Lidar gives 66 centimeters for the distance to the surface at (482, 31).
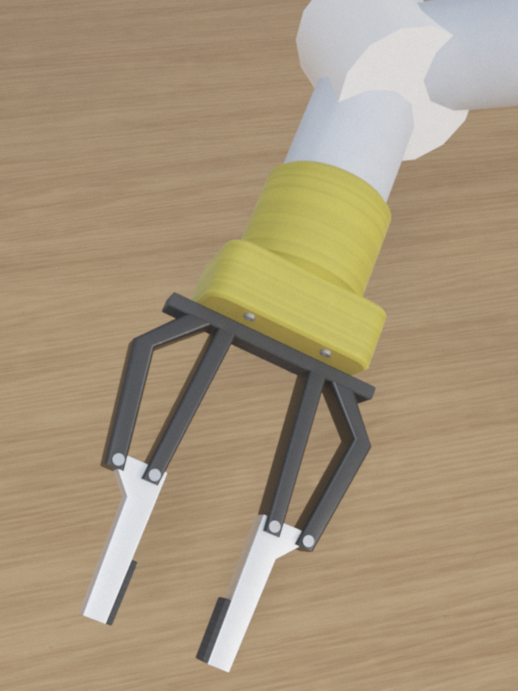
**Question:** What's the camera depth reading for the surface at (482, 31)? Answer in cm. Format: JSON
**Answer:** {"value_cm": 66}

